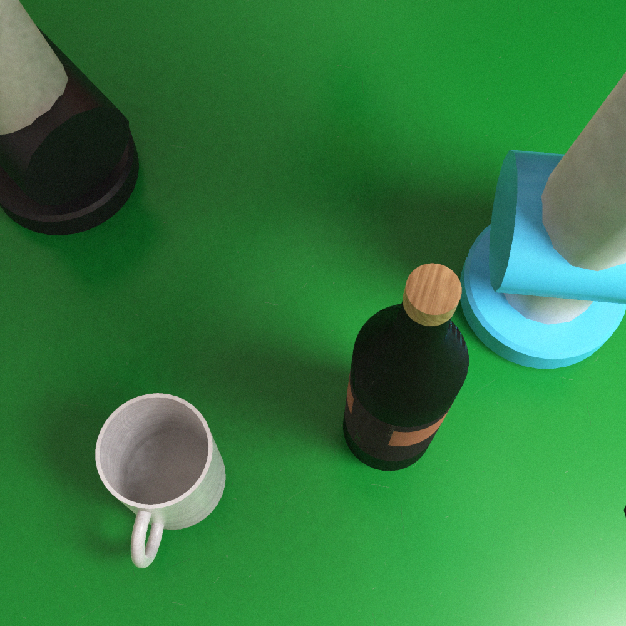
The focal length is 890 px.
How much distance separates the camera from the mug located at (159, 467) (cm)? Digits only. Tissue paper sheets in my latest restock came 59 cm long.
74

